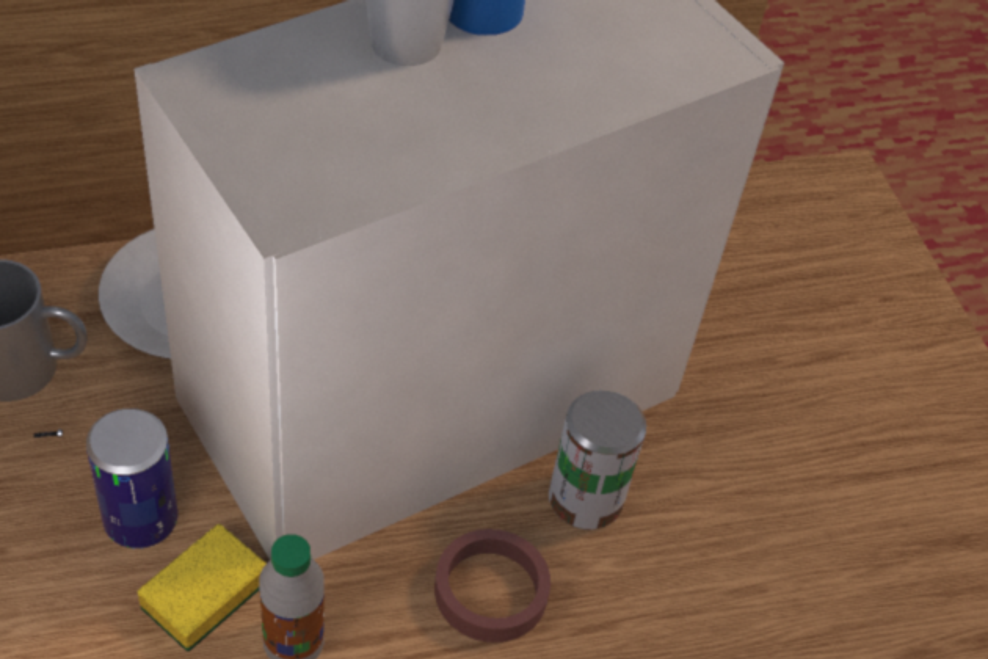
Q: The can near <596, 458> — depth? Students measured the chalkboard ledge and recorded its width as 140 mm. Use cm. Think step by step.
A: Real size ≈ 6.3 cm
Edges: (559, 448), (633, 470)
Size in the image = √((633 − 559)² + (470 − 448)²) = 77 px
Focal length ≈ 1430 px
Depth = focal length × real size ÷ size in the image = 1430 × 6.3 ÷ 77 = 117.0 cm
